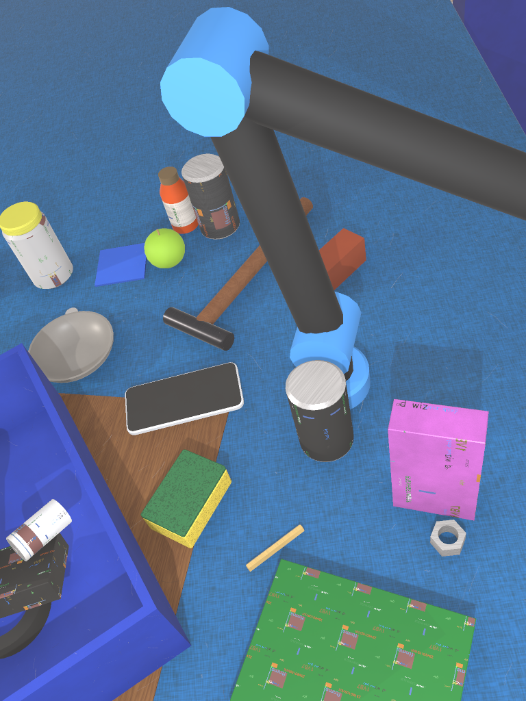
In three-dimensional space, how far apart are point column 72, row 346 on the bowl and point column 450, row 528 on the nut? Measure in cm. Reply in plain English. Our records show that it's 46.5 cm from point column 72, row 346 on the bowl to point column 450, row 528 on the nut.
The stated value is 46.5 cm.

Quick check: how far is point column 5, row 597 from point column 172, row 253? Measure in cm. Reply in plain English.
42.8 cm

